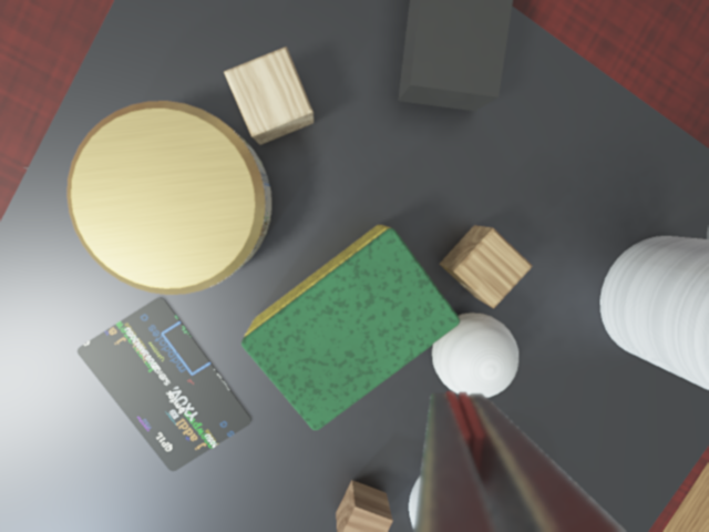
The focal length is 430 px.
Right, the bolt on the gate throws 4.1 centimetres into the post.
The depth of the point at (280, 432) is 24 centimetres.
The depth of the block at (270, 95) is 19 centimetres.
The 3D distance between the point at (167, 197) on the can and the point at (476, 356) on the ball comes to 16 centimetres.
